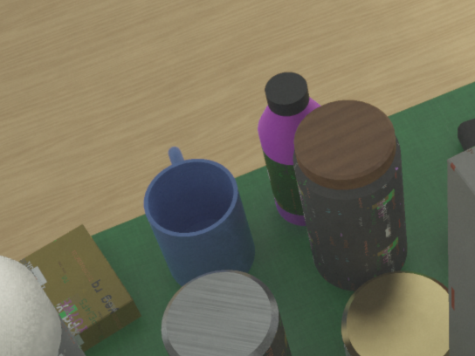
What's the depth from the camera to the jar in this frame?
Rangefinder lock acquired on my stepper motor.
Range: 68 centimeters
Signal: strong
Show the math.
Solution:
True size: about 6.9 cm
Edge pixels: (302, 204), (402, 183)
Size in pixels = sqrt((402 - 302)^2 + (204 - 183)^2) = 102 px
Focal length: about 1020 px
Depth = focal length * true size / size in pixels = 1020 * 6.9 / 102 = 69.0 cm
